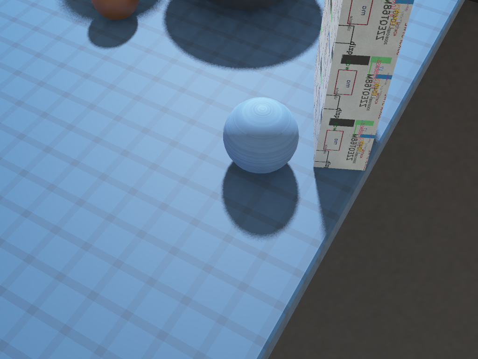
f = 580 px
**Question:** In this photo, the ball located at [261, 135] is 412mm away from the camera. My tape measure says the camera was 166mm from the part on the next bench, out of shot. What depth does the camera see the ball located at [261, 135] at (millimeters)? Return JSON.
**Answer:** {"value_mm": 412}

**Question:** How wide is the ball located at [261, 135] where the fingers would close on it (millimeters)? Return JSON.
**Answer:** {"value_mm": 55}

